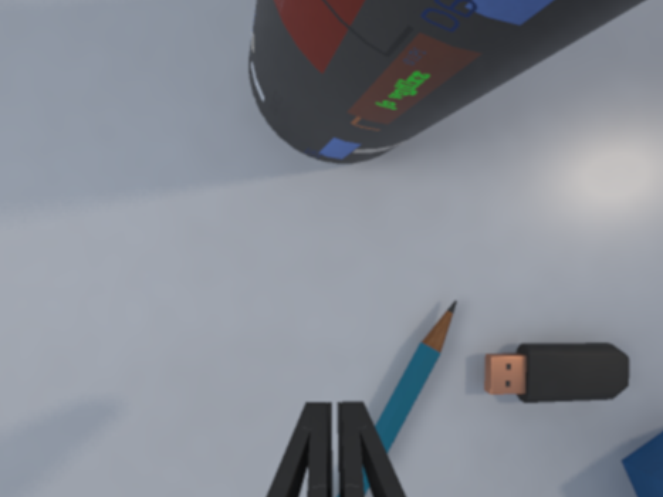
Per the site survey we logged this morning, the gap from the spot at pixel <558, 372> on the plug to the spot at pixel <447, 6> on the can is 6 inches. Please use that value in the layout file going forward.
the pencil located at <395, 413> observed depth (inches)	7
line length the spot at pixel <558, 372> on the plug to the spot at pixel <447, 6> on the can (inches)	6
